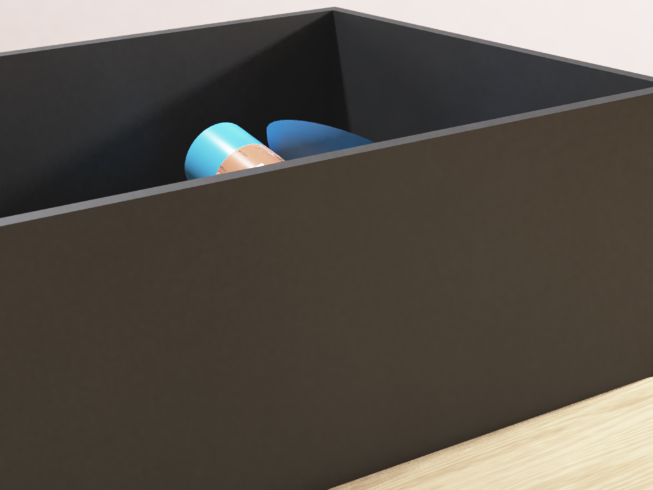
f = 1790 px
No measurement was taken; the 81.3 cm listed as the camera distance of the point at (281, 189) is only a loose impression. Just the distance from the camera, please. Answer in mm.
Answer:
1065mm
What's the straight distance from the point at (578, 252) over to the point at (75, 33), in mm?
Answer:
3686mm
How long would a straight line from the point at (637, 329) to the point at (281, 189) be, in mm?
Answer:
373mm
